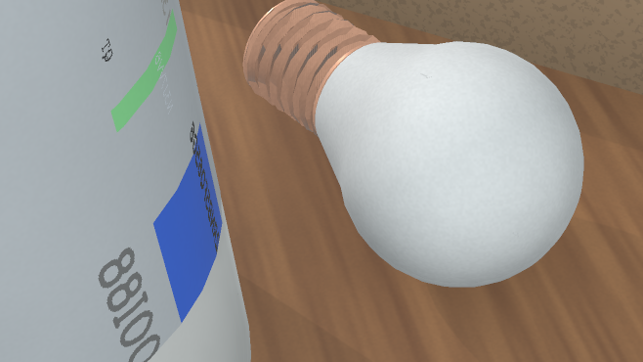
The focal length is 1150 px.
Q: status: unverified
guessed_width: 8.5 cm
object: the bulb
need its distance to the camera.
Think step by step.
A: Physical size ≈ 4.3 cm
Edges: (378, 254), (432, 44)
Size in pixels = √((432 - 378)² + (254 - 44)²) = 217 px
Depth = focal length × physical size / size in pixels = 1150 × 4.3 / 217 = 22.8 cm
